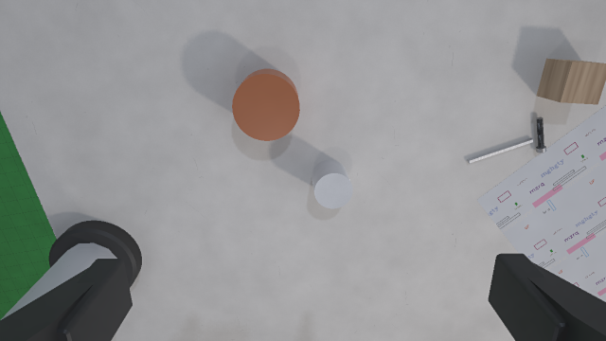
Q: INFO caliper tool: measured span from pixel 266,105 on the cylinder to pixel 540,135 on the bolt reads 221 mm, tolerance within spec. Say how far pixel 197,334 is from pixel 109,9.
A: 291 mm
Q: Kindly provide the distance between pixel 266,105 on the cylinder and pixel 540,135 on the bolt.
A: 221 mm
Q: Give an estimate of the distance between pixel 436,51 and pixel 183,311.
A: 314 mm
